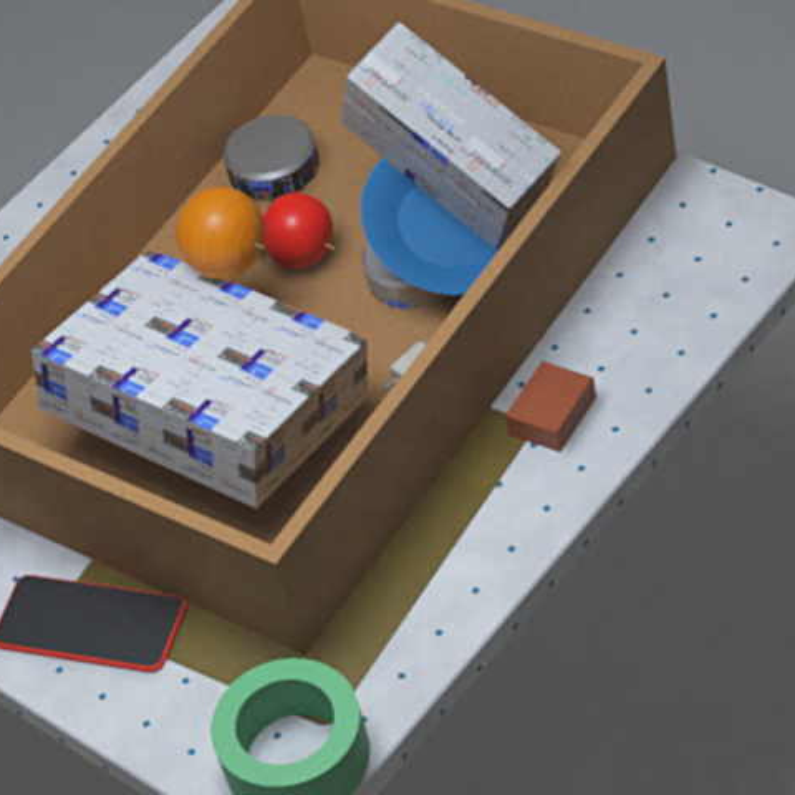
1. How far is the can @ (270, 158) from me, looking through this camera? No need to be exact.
roughly 2.4 m
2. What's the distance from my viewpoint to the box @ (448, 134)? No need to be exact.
roughly 2.2 m
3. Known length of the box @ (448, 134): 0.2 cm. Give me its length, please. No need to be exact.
Roughly 0.2 m. The 0.2 cm figure must have the wrong number or unit.
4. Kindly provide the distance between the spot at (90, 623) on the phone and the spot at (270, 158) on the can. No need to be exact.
roughly 0.5 m
